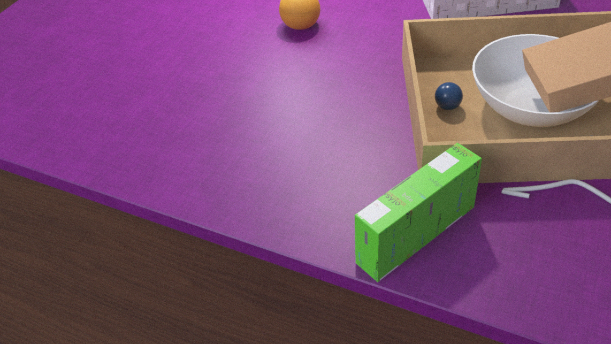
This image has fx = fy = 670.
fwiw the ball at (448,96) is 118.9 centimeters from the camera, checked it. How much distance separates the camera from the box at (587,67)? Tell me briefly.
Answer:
The camera is 109.7 centimeters from the box at (587,67).
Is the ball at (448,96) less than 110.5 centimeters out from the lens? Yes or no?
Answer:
No.
